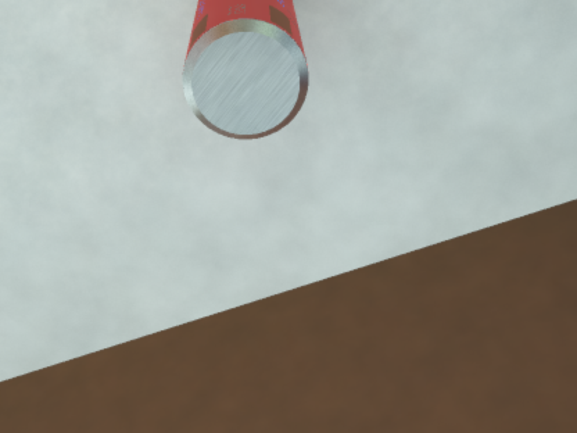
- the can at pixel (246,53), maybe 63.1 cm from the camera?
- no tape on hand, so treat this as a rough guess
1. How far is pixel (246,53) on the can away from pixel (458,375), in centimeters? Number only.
62.7
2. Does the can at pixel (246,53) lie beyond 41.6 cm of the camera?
no
